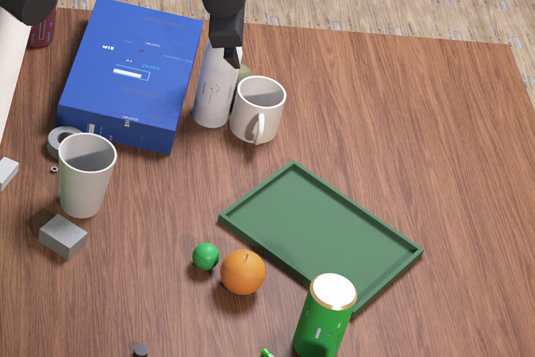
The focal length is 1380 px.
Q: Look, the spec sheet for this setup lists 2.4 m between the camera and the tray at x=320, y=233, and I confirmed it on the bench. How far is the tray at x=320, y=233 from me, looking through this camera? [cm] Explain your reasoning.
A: Distance: about 240.0 cm (your figure)
Answer: 240.0 cm
